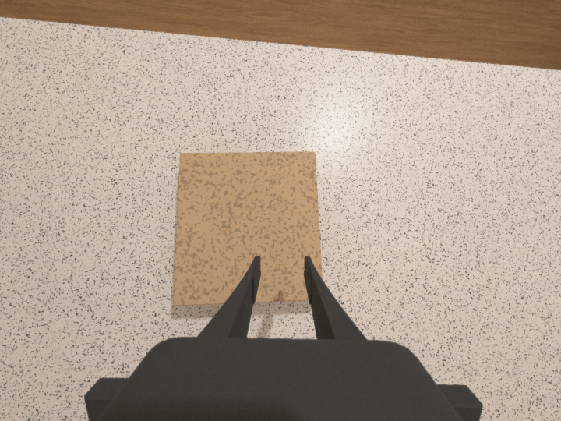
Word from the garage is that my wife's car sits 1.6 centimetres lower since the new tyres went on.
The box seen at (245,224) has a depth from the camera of 19 centimetres.
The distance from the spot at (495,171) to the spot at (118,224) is 42 centimetres.
